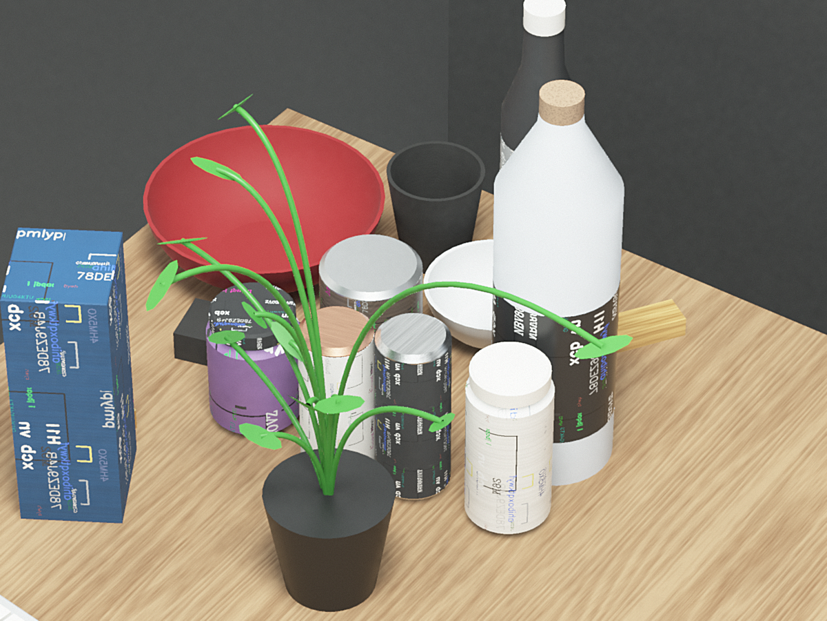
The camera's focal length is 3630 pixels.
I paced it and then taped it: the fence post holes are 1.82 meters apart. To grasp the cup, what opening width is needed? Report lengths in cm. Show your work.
Depth ≈ 272.0 cm
Edge pixels: (393, 213), (479, 197)
Apparent span = √((479 − 393)² + (213 − 197)²) = 87 px
Actual span = depth × apparent span ÷ focal length = 272.0 × 87 ÷ 3630 = 6.5 cm
